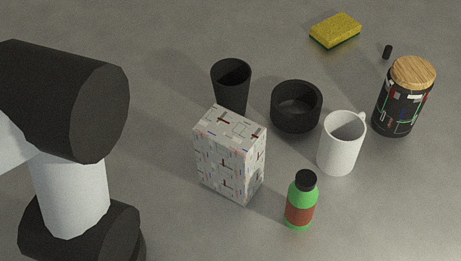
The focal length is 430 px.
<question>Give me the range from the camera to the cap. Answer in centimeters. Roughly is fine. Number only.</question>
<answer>89</answer>
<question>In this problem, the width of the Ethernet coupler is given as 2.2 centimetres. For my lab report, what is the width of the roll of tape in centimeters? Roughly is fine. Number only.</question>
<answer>9</answer>
